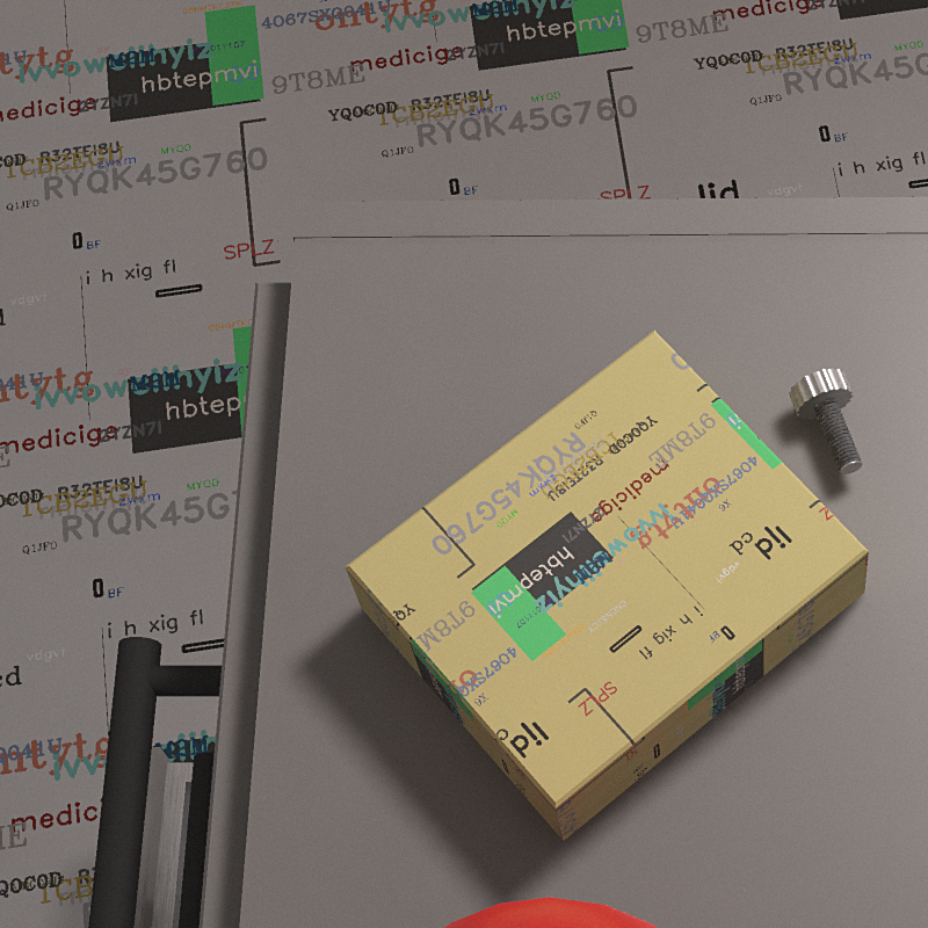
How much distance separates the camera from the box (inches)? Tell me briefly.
Looks like 22.2 inches.

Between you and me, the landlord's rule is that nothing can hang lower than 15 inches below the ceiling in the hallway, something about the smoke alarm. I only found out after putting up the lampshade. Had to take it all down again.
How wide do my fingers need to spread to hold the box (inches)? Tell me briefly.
It's about 3.7 inches across.

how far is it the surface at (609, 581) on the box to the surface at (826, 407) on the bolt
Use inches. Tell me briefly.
2.9 inches

